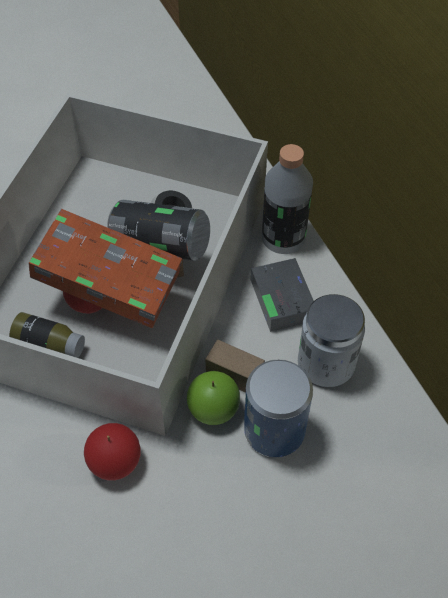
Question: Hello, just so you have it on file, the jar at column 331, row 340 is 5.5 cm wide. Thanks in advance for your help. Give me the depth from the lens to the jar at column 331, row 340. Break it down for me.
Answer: Real span: about 5.5 cm (your figure)
Edge pixels: (302, 333), (360, 348)
Apparent span = sqrt((360 - 302)^2 + (348 - 333)^2) = 60 px
Focal length: about 790 px
Distance = focal length * real span / apparent span = 790 * 5.5 / 60 = 72.4 cm
